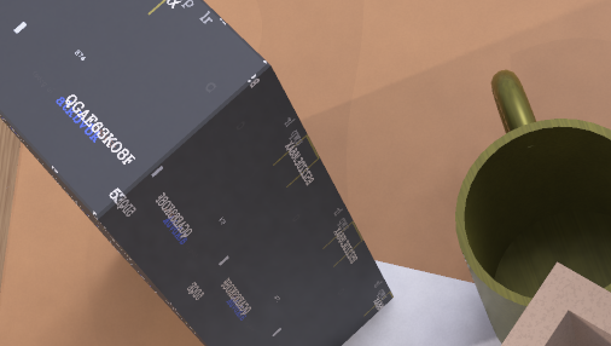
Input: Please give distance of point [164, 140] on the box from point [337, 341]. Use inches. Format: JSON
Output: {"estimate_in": 7.2}
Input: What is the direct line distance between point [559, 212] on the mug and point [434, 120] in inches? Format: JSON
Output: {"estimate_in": 2.5}
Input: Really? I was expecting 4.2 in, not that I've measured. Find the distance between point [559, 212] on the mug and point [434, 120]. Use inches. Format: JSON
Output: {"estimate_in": 2.5}
